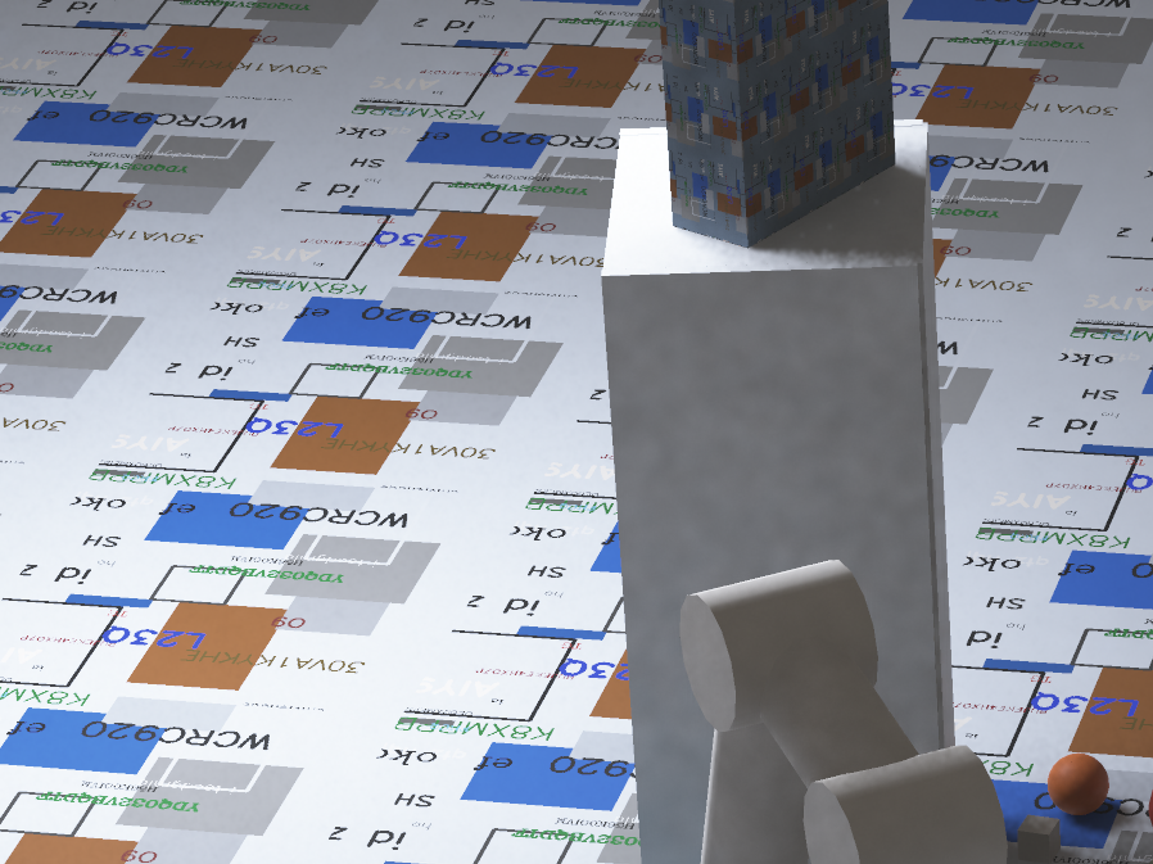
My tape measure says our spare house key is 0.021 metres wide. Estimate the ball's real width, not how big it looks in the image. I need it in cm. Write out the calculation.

Depth ≈ 505.8 cm
Endpoints: (1048, 784), (1108, 784)
Apparent span = 1108 − 1048 = 60 px
Focal length ≈ 7020 px
Real span = depth × apparent span ÷ focal length = 505.8 × 60 ÷ 7020 = 4.3 cm
